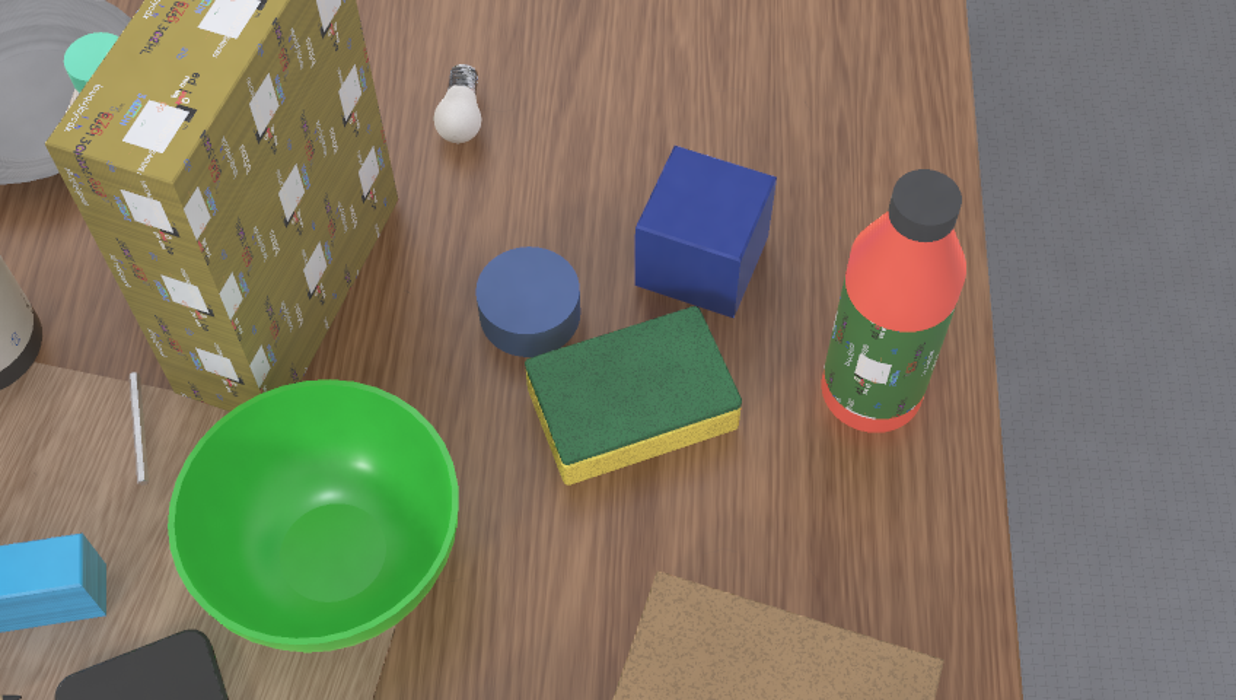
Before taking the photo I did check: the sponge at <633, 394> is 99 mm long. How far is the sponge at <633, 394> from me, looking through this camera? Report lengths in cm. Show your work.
Physical size ~ 9.9 cm (as stated)
Edges: (541, 424), (723, 363)
Size in the image = sqrt((723 - 541)**2 + (424 - 363)**2) = 192 px
Focal length ~ 1540 px
Distance = focal length * physical size / size in the image = 1540 * 9.9 / 192 = 79.4 cm
